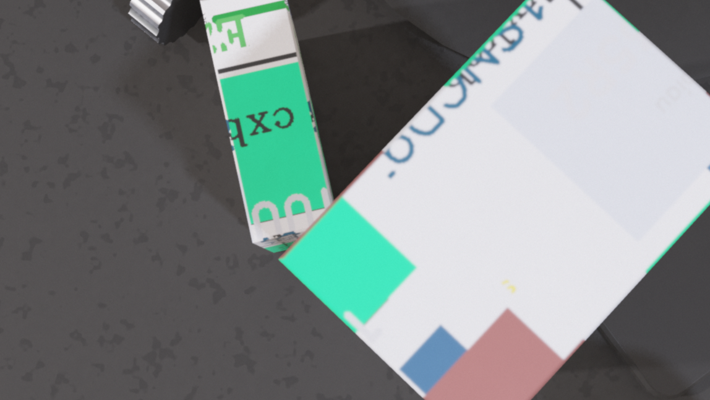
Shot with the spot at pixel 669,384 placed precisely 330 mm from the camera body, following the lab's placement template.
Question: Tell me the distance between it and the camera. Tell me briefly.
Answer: You said it's 330 mm.

